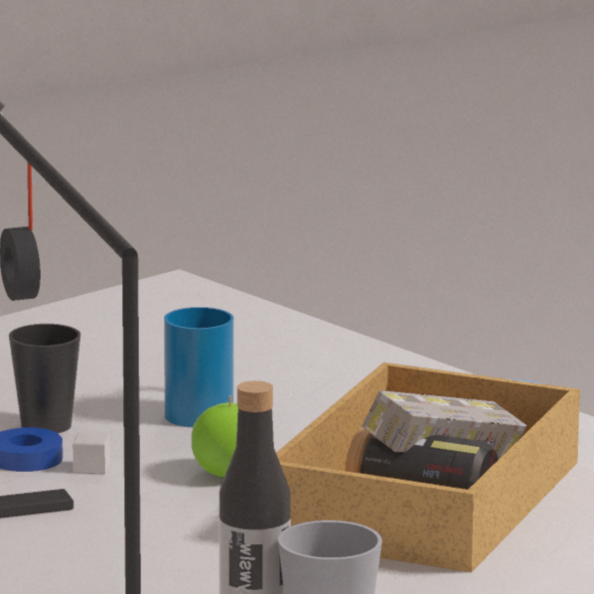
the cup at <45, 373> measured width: 0.06 metres.
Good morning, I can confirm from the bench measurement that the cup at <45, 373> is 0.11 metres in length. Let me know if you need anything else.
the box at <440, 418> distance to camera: 3.57 metres.
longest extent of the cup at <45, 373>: 0.11 metres.
